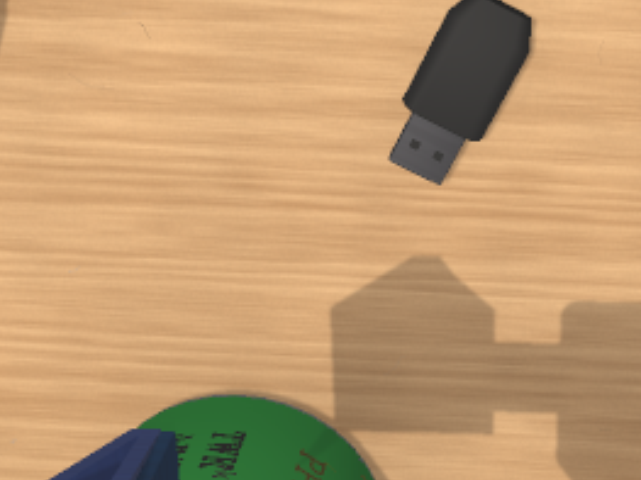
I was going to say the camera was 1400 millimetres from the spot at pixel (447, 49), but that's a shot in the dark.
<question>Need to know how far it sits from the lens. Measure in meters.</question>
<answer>0.244</answer>
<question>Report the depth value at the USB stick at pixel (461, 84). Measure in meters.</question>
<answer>0.246</answer>
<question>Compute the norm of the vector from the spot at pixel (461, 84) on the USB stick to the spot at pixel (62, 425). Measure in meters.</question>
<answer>0.124</answer>
